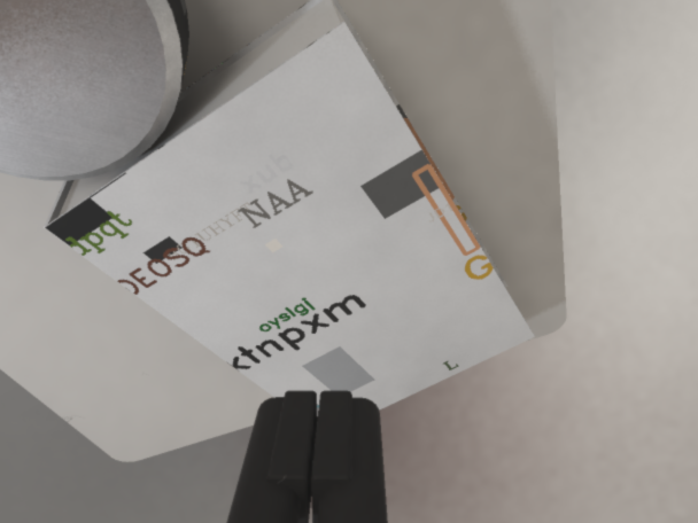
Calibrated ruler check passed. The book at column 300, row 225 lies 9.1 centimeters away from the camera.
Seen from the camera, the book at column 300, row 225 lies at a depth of 9.1 centimeters.
